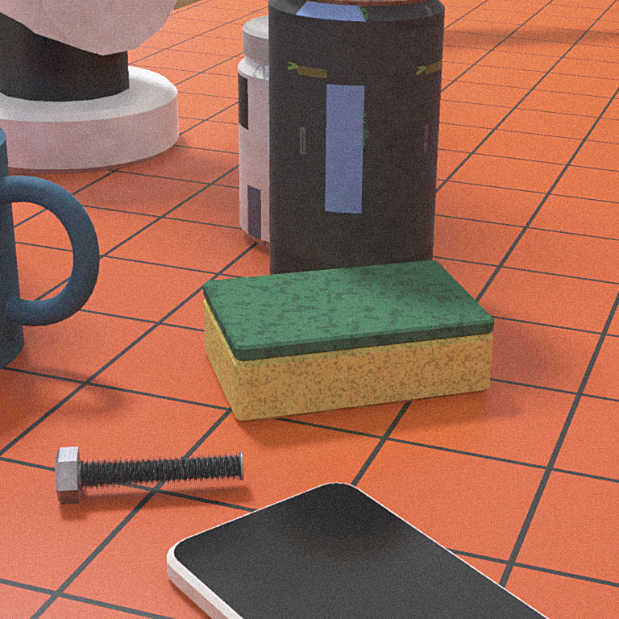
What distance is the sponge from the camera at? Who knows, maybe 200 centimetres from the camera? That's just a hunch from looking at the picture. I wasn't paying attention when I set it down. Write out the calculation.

Physical size ≈ 11.1 cm
Endpoints: (207, 353), (493, 327)
Size in pixels = sqrt((493 - 207)^2 + (353 - 327)^2) = 287 px
Focal length ≈ 1280 px
Depth = focal length * physical size / size in pixels = 1280 * 11.1 / 287 = 49.5 cm
